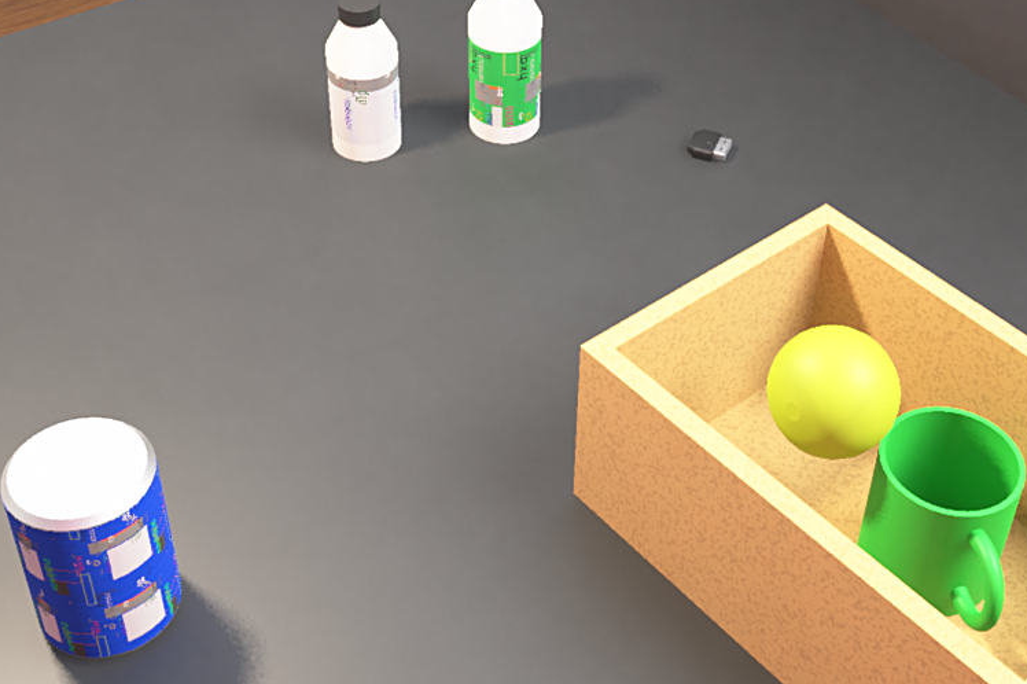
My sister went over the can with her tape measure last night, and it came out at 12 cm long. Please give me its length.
It's 12 cm long.
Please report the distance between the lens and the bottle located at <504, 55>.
The camera is 108.9 cm from the bottle located at <504, 55>.
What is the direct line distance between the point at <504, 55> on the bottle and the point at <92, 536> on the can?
I get 48.2 cm.
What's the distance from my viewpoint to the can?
That's 71.7 cm.
